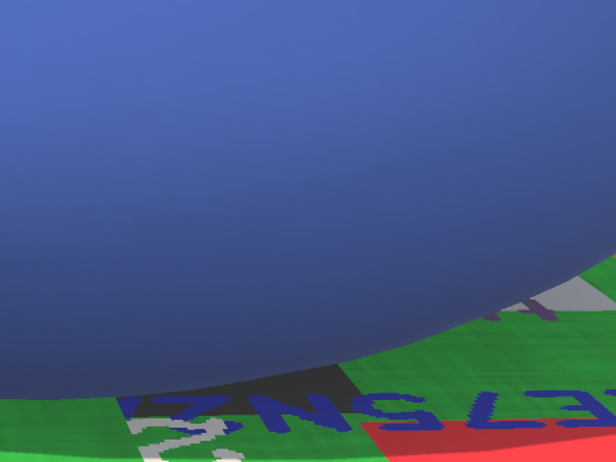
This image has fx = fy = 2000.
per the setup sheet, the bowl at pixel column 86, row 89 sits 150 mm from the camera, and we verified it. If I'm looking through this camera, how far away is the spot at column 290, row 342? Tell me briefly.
The z-distance from the camera to the spot at column 290, row 342 is 189 mm.
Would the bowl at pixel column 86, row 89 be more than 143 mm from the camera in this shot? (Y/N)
Y
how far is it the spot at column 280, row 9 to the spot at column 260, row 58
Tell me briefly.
The spot at column 280, row 9 and the spot at column 260, row 58 are 4 mm apart.
